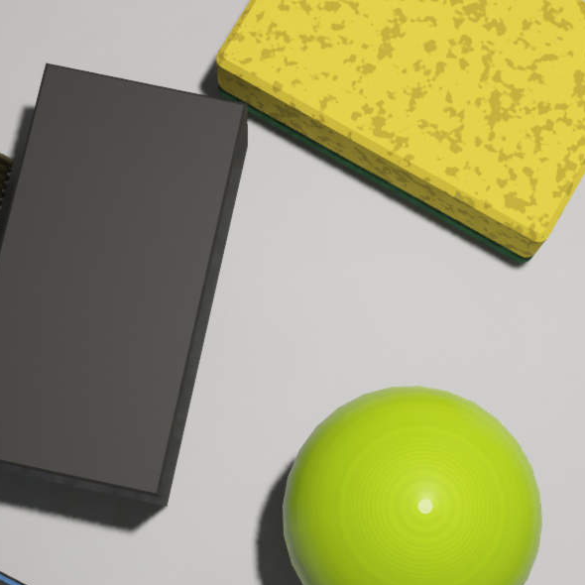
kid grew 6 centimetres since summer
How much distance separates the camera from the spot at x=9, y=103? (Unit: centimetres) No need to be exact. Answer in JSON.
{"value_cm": 44}
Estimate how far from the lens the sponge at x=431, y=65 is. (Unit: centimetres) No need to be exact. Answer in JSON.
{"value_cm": 42}
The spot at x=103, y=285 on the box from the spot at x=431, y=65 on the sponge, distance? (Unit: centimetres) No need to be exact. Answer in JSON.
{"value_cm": 11}
